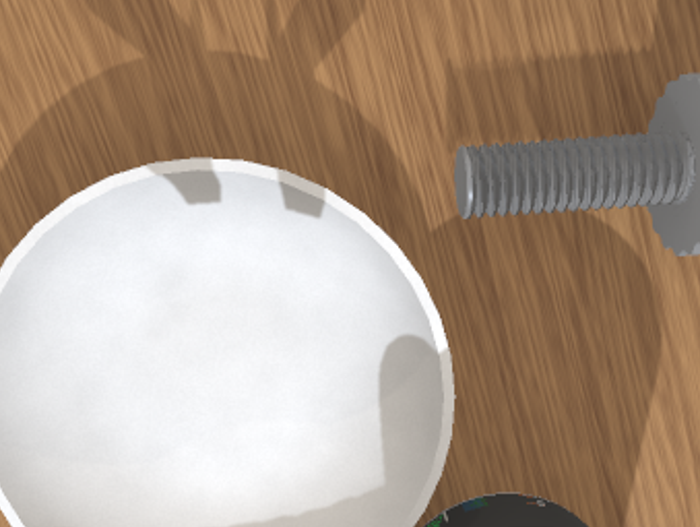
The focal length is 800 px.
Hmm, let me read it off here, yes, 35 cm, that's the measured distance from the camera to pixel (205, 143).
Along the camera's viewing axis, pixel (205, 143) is 35 cm out.
